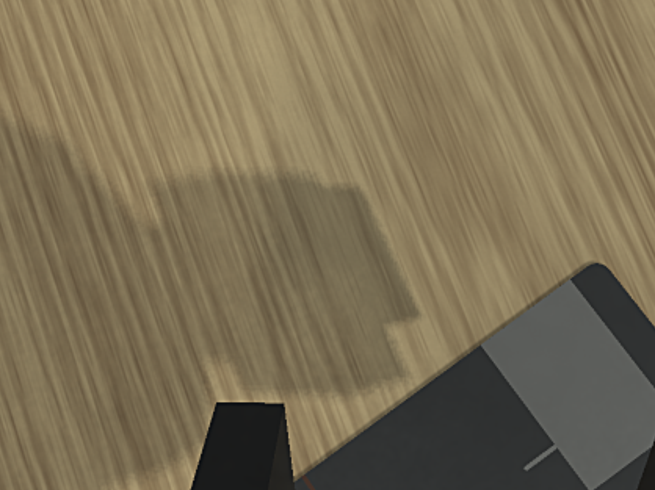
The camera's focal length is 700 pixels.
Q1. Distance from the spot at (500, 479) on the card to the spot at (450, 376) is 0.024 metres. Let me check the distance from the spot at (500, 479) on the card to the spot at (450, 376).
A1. 0.024 metres

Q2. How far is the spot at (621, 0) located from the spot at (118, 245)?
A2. approximately 0.127 metres

